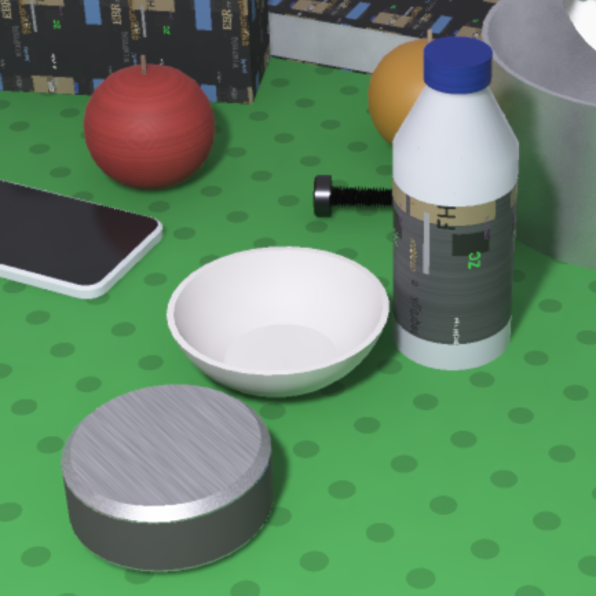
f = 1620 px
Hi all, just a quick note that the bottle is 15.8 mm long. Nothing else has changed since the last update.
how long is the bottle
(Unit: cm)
I think there's been a mix-up: it looks like 15.8 cm, not 15.8 mm.
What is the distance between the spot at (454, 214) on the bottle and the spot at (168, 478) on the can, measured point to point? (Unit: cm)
About 17.2 cm.
